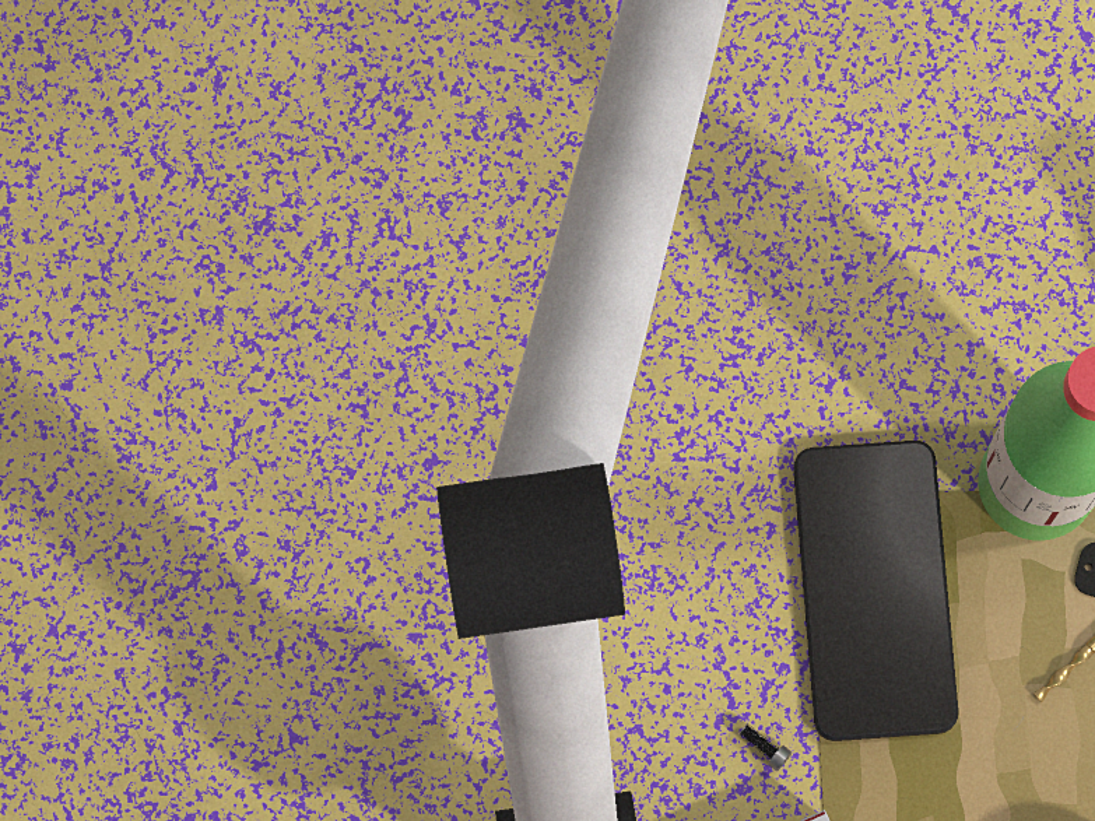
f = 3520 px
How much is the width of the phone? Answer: 0.07 metres
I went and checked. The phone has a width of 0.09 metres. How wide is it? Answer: 0.09 metres
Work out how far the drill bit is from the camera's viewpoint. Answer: 2.24 metres
